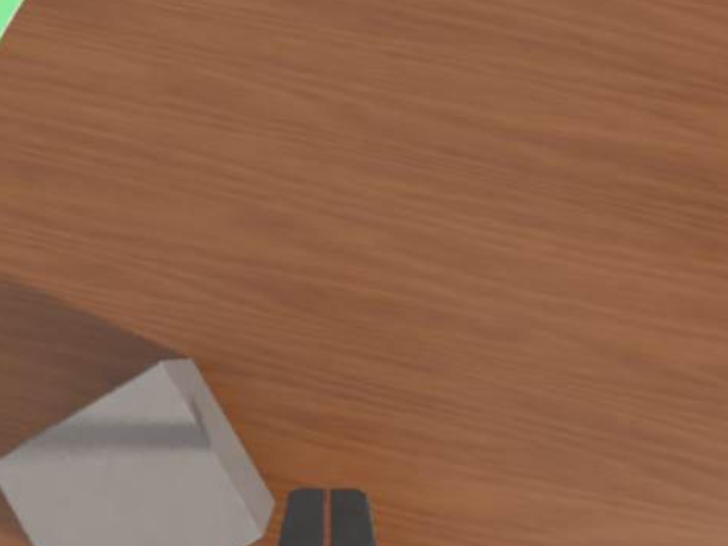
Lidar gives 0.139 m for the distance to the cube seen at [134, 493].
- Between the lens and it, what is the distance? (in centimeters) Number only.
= 13.9
